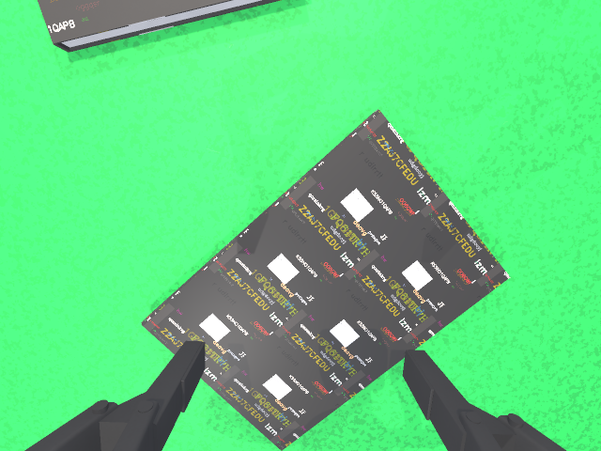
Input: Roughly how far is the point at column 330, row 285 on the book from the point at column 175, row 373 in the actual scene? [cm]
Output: Around 10.8 centimetres
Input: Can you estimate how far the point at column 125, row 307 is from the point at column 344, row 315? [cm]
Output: Around 16.1 centimetres
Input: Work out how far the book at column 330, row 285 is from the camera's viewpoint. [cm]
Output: Around 19.5 centimetres
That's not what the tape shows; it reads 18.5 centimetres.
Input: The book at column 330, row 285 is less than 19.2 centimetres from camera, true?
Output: Yes
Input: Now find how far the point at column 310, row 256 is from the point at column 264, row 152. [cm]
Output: Around 7.2 centimetres
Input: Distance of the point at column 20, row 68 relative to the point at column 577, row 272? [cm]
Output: Around 38.6 centimetres
